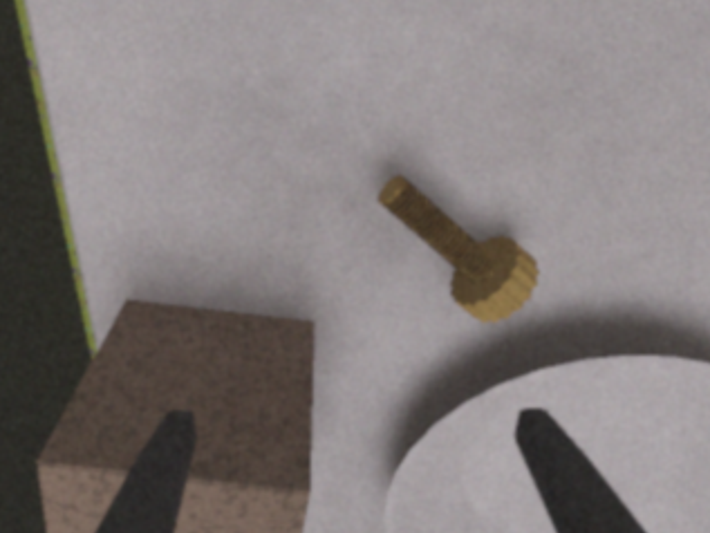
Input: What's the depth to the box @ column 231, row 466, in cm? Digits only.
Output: 15.6
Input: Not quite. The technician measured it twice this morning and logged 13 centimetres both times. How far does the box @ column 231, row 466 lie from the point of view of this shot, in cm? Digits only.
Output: 13
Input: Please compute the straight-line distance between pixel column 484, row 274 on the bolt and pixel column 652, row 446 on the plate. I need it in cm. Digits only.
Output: 11
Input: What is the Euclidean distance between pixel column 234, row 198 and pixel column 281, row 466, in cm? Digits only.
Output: 7.2
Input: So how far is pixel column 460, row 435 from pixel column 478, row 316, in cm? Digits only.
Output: 6
